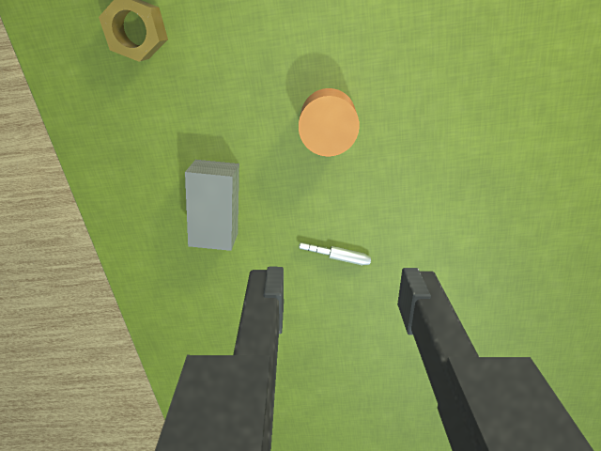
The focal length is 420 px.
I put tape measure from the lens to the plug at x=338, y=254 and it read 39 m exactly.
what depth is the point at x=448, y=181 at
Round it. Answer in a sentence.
I'd estimate 37 cm.

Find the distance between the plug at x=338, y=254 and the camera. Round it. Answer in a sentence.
That 39 m doesn't fit this picture. I'd estimate 39 cm.

